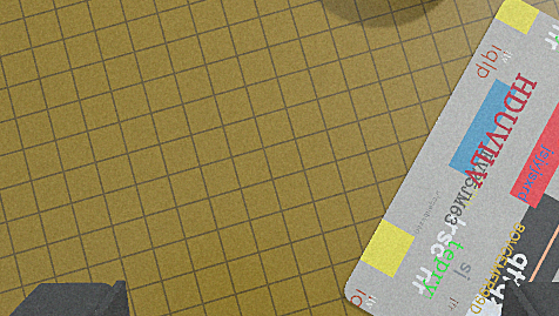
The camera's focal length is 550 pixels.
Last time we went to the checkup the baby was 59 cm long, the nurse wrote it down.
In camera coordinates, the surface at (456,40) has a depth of 13.8 cm.
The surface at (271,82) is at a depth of 13.9 cm.
